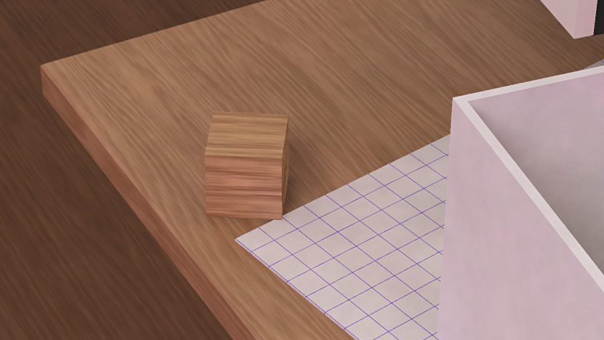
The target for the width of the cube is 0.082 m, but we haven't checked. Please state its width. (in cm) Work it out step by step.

Distance ≈ 111.9 cm
Opposite edges: (205, 163), (287, 167)
Size in the image = √((287 − 205)² + (167 − 163)²) = 82 px
Focal length ≈ 1770 px
True size = distance × size in the image / focal length = 111.9 × 82 / 1770 = 5.2 cm
